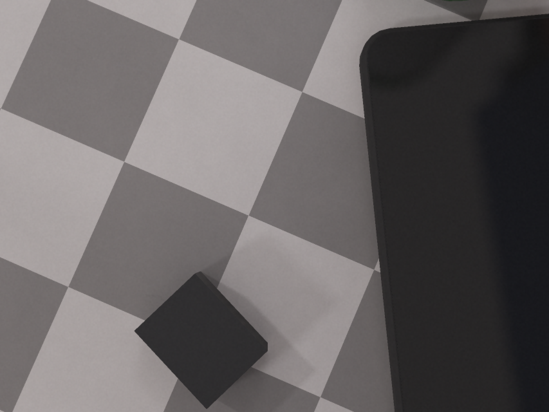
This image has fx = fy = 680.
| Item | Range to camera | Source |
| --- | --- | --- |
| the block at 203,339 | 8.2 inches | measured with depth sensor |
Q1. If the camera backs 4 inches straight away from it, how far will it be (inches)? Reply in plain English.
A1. Going by the figure you gave, it's 12.2 inches.

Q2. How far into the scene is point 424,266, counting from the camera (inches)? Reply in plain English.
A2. 8.7 inches.

